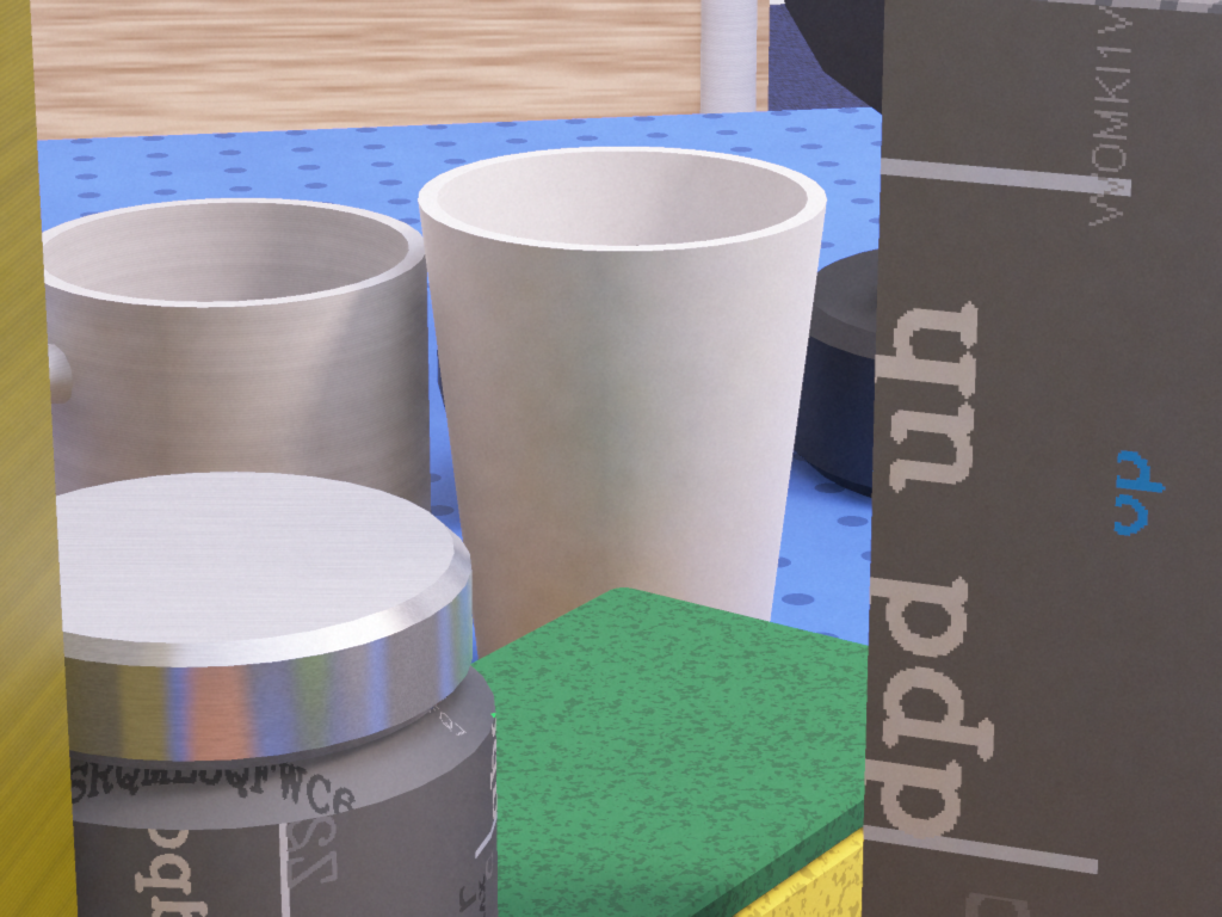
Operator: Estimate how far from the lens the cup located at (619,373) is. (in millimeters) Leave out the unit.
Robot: 569
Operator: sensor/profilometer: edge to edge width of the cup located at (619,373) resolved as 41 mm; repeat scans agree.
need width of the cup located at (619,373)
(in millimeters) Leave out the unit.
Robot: 41
